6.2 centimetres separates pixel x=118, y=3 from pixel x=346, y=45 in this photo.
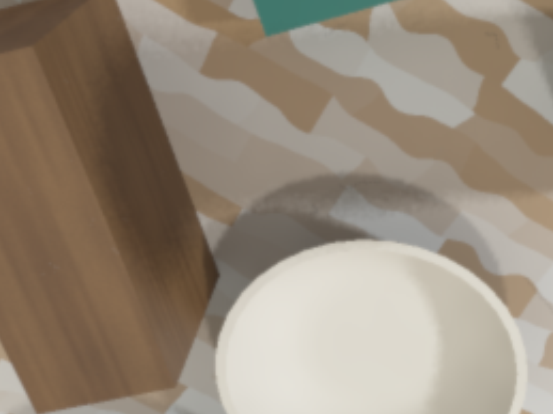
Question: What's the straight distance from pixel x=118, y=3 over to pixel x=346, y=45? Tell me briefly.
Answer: Straight-line distance, pixel x=118, y=3 to pixel x=346, y=45: 6.2 centimetres.

